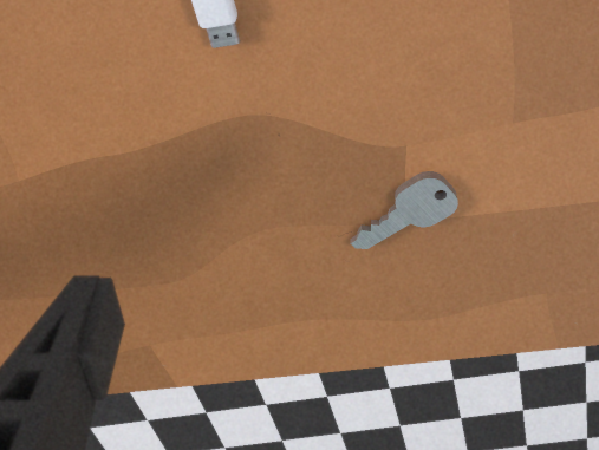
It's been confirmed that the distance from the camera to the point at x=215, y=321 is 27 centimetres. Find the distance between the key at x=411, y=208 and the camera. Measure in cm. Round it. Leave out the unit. 23
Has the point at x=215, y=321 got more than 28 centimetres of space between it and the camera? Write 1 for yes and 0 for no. 0
